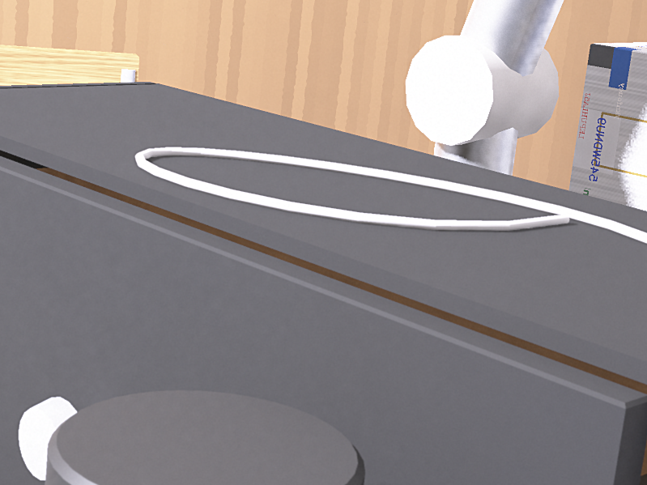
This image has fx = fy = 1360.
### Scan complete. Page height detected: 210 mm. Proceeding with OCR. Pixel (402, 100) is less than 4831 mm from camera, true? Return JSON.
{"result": true}

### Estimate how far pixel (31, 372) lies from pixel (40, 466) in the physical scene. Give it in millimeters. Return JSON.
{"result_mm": 58}

